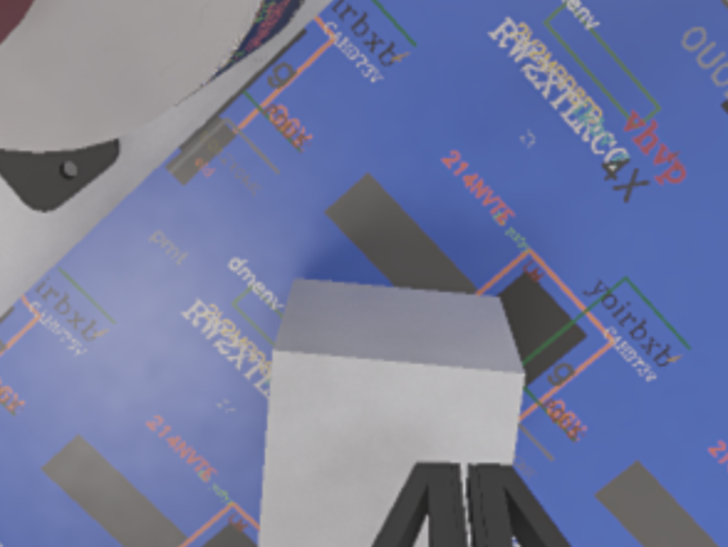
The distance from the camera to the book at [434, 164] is 227 mm.
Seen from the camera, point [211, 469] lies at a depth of 248 mm.
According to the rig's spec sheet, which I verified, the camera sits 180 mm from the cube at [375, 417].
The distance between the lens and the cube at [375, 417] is 180 mm.
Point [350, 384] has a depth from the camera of 178 mm.
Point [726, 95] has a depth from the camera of 205 mm.
